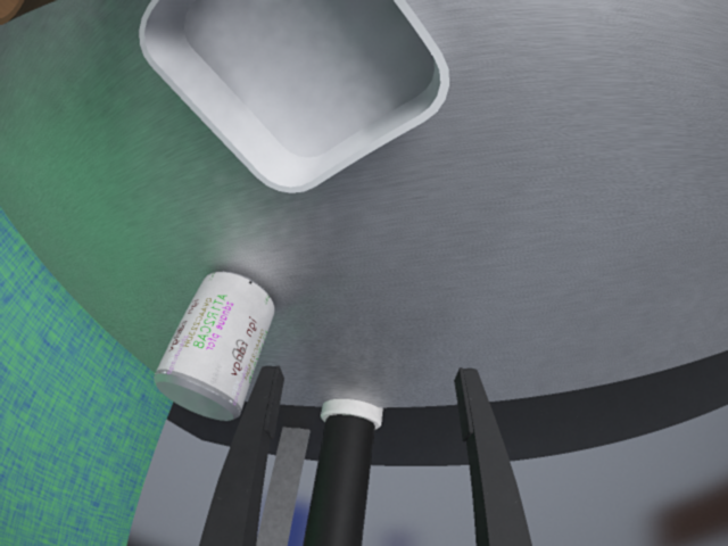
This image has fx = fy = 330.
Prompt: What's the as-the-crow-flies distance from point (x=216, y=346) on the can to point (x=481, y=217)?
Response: ~20.3 centimetres.

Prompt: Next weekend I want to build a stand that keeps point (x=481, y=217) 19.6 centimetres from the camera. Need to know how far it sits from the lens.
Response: ~19.9 centimetres.

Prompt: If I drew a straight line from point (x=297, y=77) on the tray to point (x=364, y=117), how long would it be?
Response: ~4.2 centimetres.

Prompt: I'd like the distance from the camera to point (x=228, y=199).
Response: ~21.2 centimetres.

